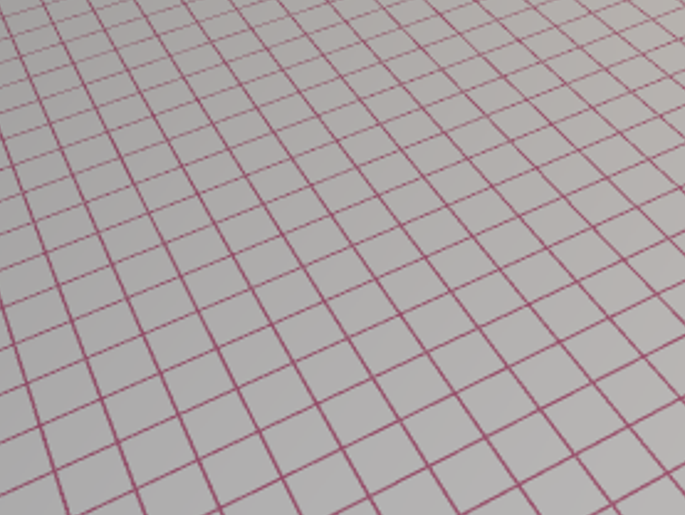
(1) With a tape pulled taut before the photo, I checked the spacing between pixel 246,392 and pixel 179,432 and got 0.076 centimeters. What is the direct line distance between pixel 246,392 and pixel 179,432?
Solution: I think there's been a mix-up: it looks like 2.5 centimeters, not 0.076 centimeters.
